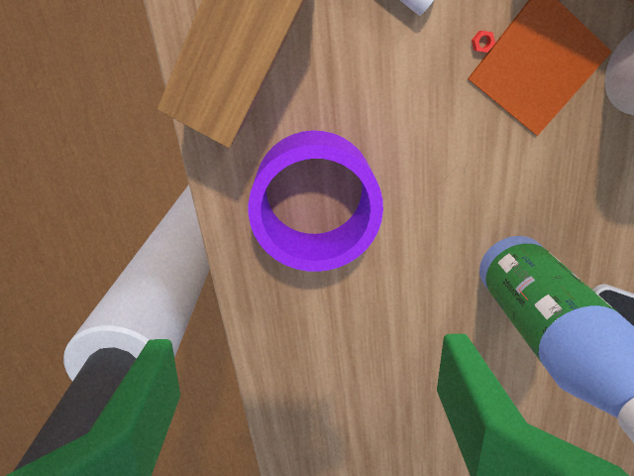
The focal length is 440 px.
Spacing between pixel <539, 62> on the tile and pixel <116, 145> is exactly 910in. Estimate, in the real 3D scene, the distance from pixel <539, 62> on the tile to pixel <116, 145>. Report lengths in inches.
I think there's been a mix-up: it looks like 46.9in, not 910in.
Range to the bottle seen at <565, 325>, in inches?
Its depth is about 10.7in.
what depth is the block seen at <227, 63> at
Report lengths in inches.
It's roughly 9.5in from the lens.
